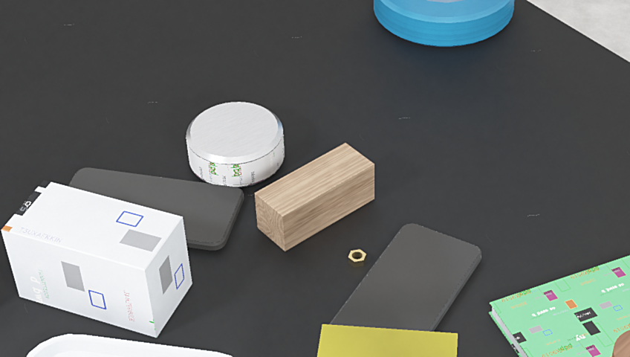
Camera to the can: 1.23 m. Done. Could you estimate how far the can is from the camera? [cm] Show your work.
Depth ≈ 123.0 cm (given)
No estimate is needed, so the answer is 123.0 cm.
